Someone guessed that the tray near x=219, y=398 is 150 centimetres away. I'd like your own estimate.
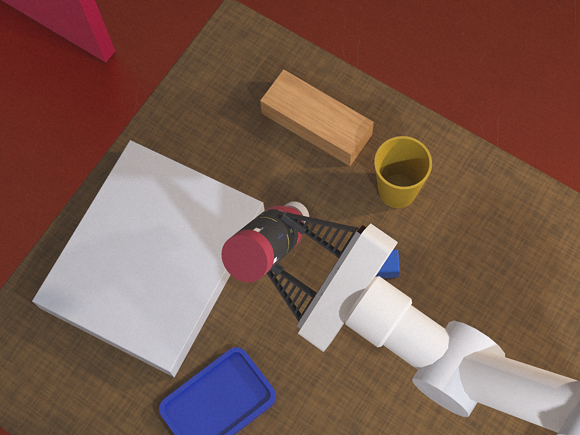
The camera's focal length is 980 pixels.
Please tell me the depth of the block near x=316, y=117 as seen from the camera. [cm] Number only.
118.8
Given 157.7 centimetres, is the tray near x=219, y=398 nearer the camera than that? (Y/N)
Y
